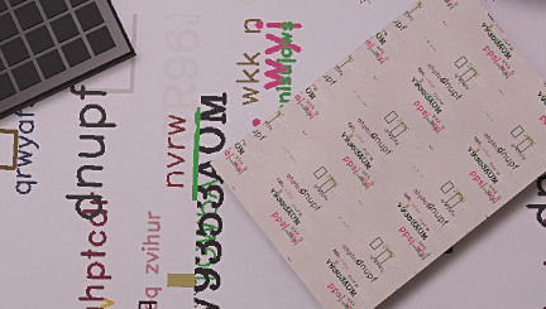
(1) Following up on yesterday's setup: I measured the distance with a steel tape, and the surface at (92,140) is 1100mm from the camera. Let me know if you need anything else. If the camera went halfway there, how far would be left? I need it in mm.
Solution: 550mm
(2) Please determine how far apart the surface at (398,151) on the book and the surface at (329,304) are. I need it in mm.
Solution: around 109mm
